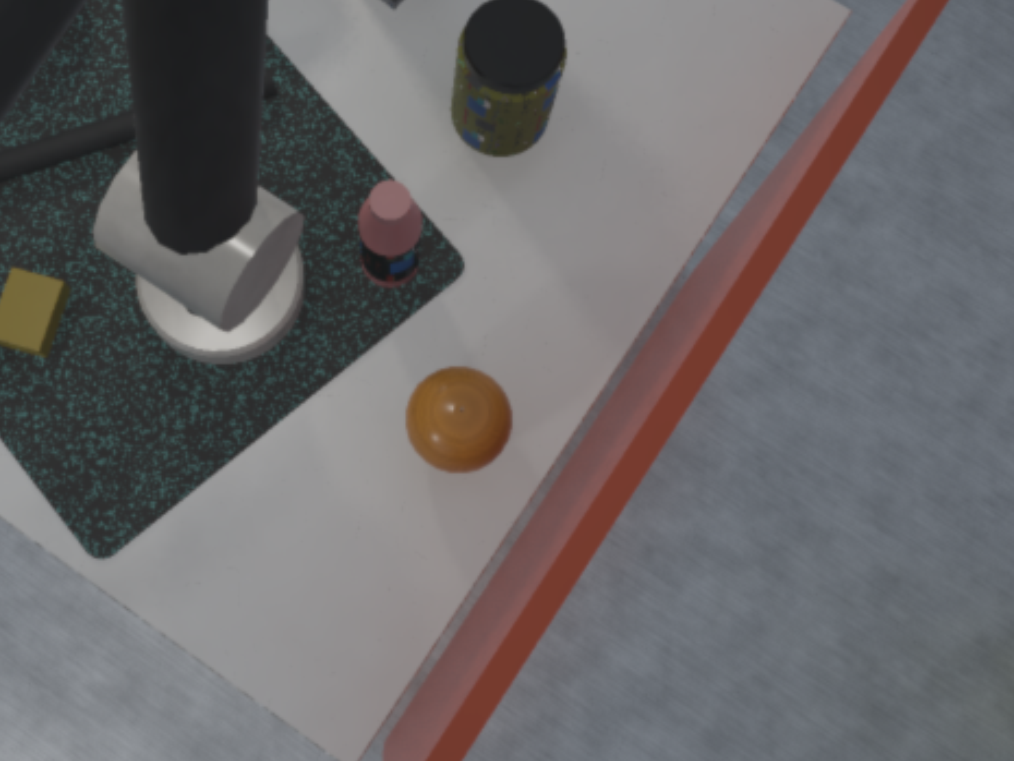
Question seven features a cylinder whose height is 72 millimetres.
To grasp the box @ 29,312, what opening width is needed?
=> The box @ 29,312: about 50 millimetres.
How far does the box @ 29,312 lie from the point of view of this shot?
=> Its depth is about 1025 millimetres.
